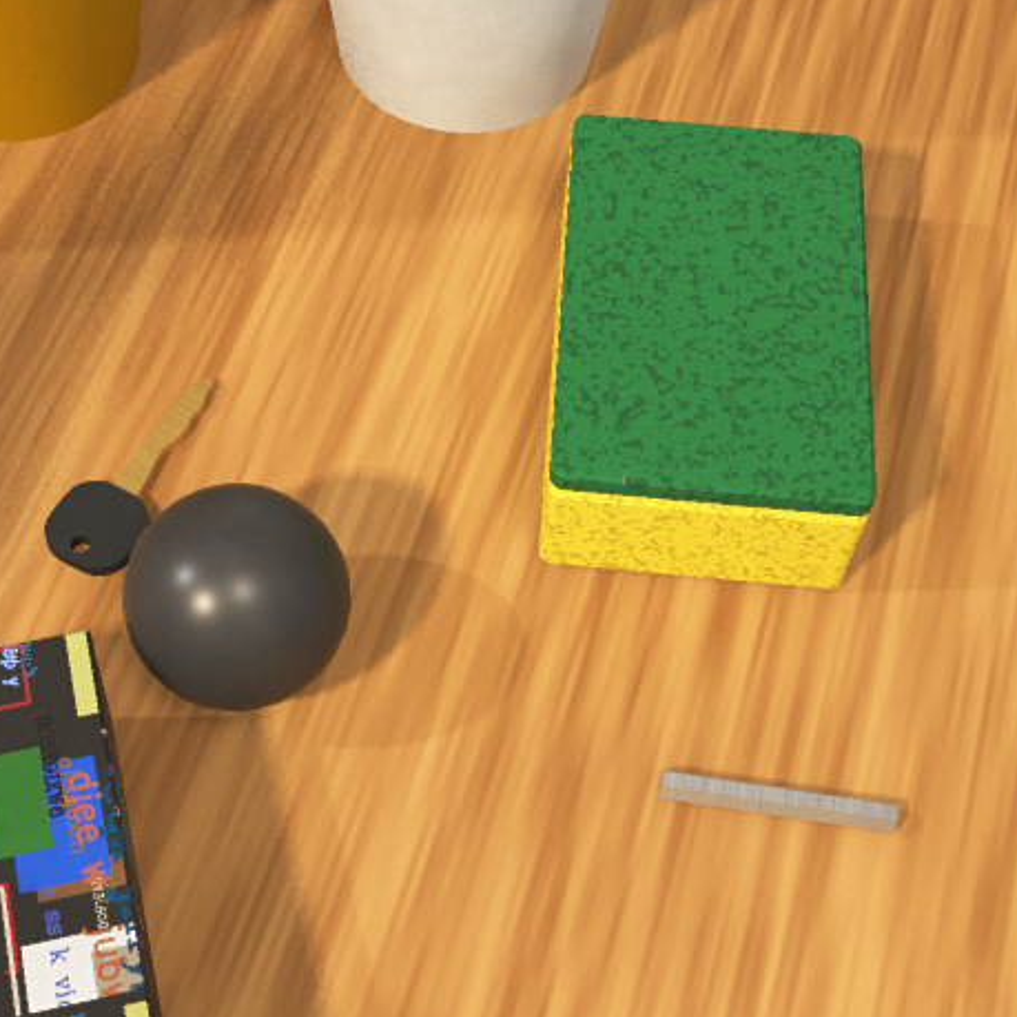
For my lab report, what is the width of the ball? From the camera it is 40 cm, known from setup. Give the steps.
Depth = 40.0 cm (from the question)
Edges: (122, 597), (348, 597)
Size in pixels = 348 - 122 = 226 px
Focal length: about 1950 px
True size = depth * size in pixels / focal length = 40.0 * 226 / 1950 = 4.6 cm
